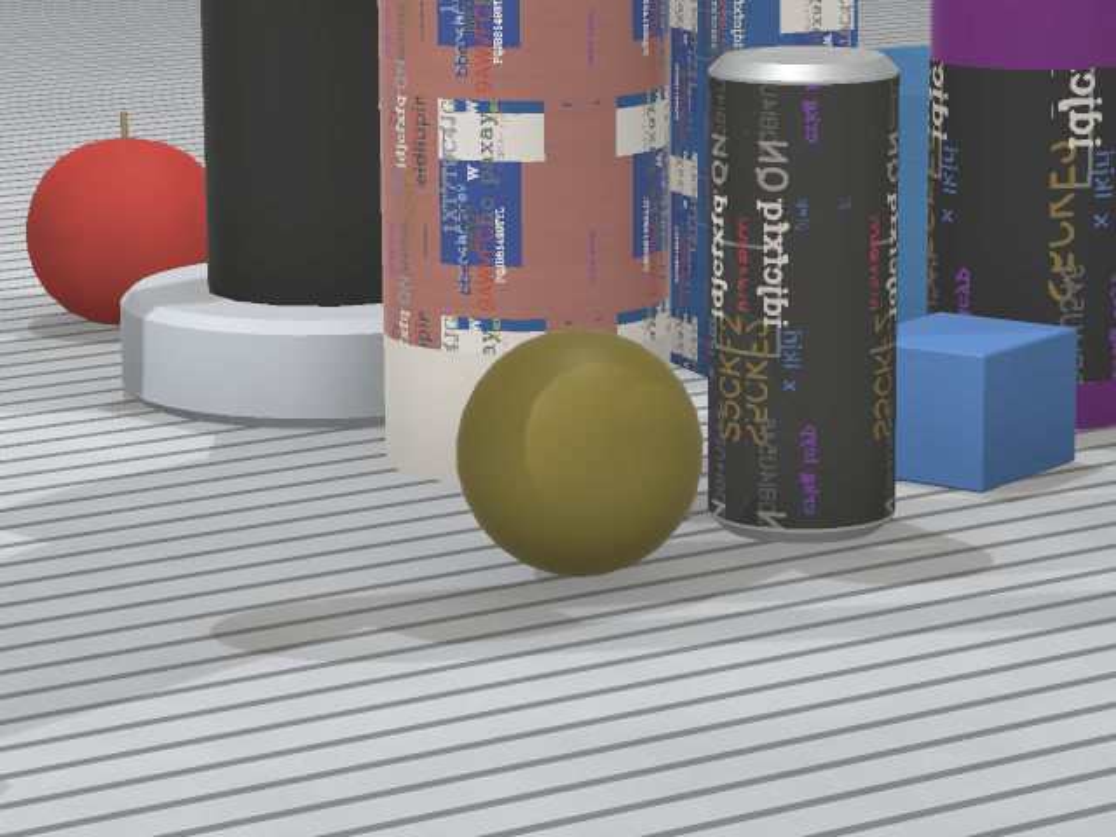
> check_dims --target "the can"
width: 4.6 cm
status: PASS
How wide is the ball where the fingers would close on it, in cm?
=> Approximately 5.7 cm
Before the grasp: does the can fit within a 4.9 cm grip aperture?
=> Yep
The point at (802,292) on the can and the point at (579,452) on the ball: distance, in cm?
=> Approximately 8.1 cm
